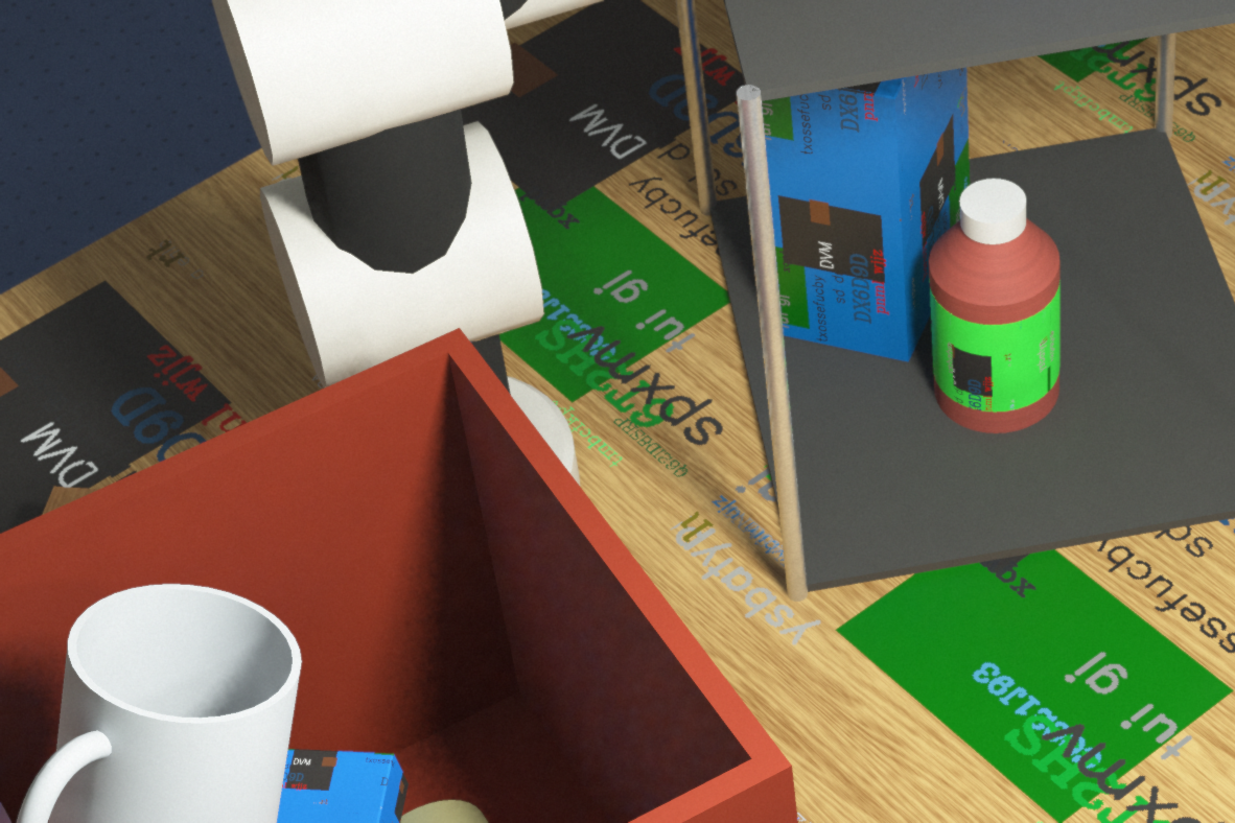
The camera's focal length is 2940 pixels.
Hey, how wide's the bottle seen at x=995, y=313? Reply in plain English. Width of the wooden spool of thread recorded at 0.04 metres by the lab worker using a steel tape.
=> The bottle seen at x=995, y=313 measures 0.06 metres across.
